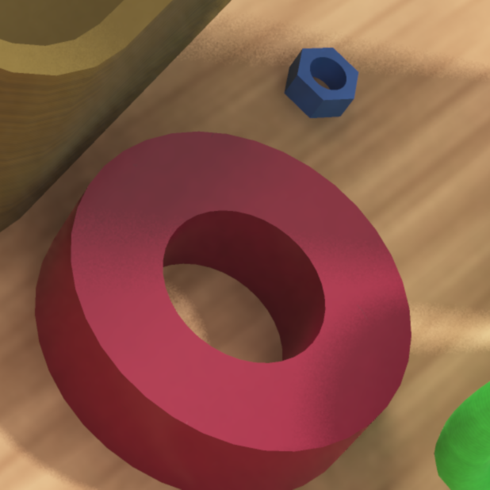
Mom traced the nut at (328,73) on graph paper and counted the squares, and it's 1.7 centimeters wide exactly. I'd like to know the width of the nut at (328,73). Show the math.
True size = 1.7 cm (as stated)
So the width is 1.7 cm.
